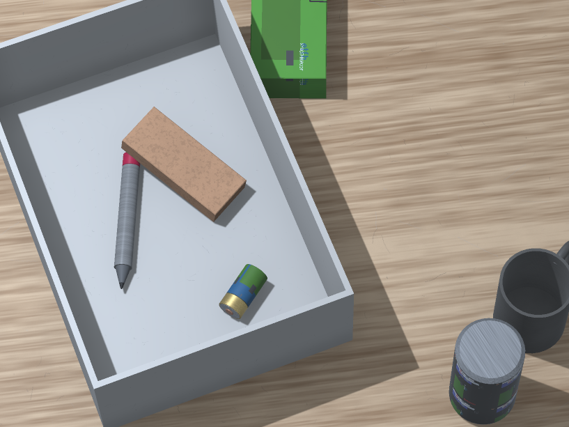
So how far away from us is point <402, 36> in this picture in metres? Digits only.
2.42
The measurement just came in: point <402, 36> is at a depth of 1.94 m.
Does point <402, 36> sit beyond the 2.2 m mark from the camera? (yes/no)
no
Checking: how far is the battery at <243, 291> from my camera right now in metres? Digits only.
1.82
